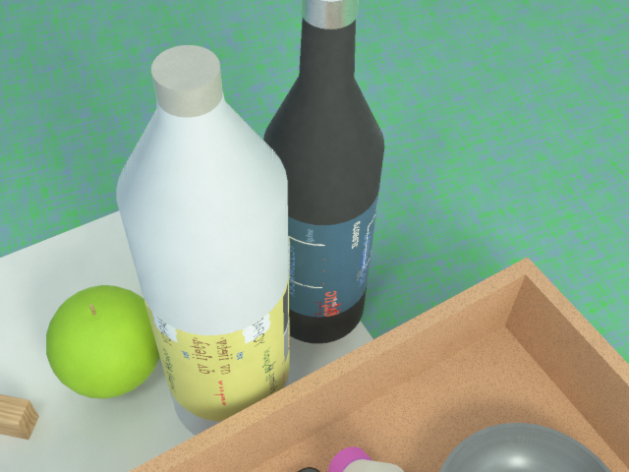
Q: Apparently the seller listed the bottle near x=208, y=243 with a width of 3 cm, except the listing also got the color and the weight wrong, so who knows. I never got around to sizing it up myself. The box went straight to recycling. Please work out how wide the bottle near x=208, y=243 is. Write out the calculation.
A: Distance ≈ 40.9 cm
Endpoints: (131, 255), (287, 212)
Size in pixels = √((287 − 131)² + (255 − 212)²) = 162 px
Focal length ≈ 790 px
Physical size = distance × size in pixels / focal length = 40.9 × 162 / 790 = 8.4 cm
